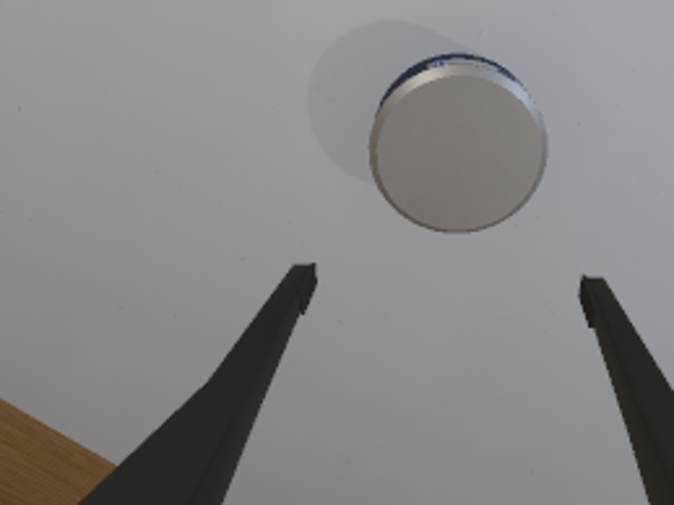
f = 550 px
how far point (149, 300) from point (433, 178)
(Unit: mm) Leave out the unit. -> 195
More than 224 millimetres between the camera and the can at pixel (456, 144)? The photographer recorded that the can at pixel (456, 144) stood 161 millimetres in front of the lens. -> nope
